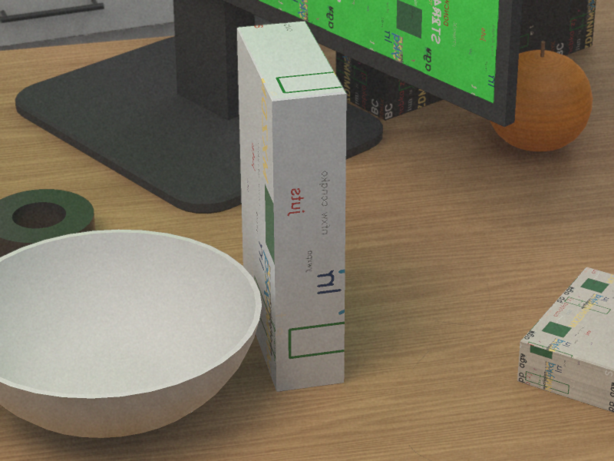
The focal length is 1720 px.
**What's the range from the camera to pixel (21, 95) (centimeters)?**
118.7 cm.

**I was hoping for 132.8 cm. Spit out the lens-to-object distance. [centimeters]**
118.7 cm.

